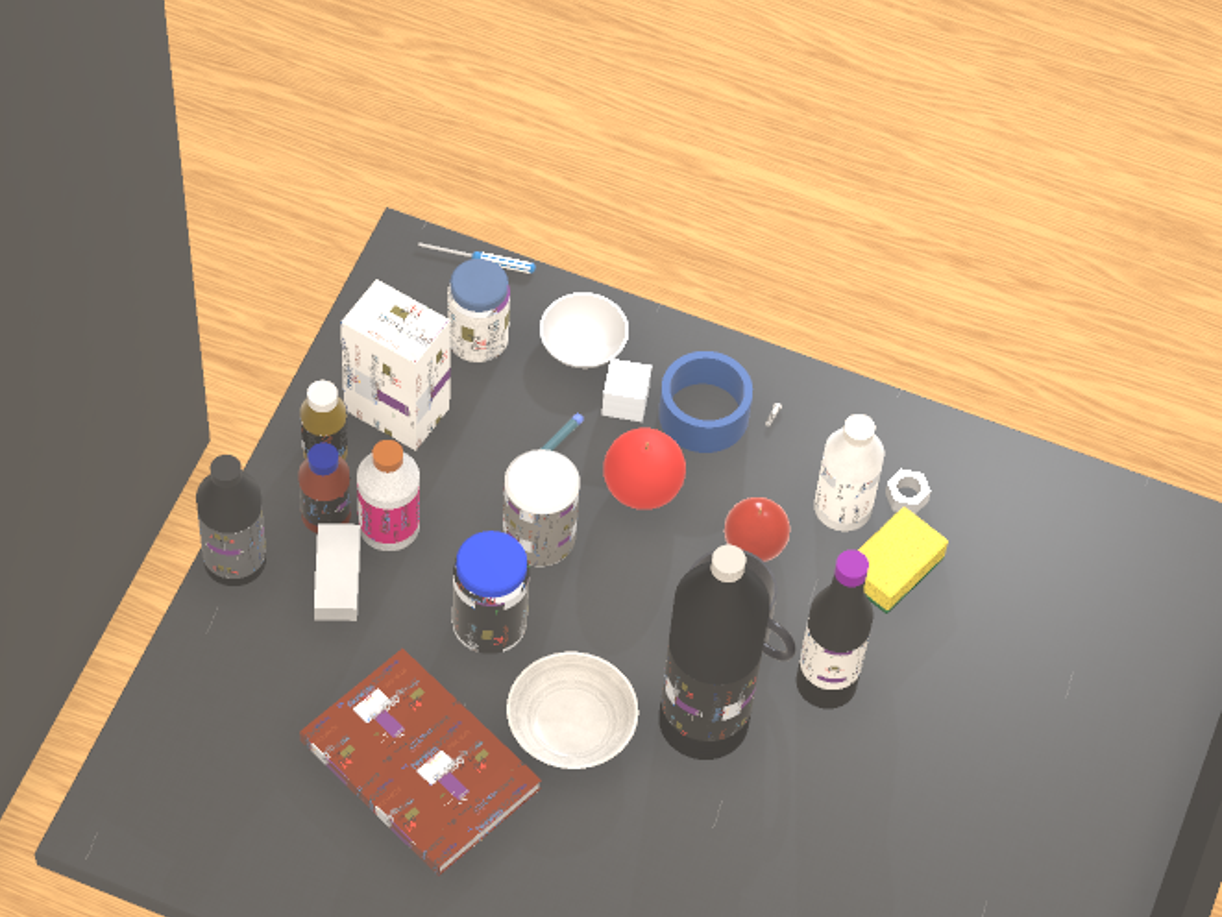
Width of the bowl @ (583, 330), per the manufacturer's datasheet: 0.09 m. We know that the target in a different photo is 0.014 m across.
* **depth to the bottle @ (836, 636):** 3.08 m
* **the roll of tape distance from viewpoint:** 3.38 m
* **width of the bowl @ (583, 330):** 0.09 m
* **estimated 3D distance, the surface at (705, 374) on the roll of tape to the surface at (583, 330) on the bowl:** 0.14 m
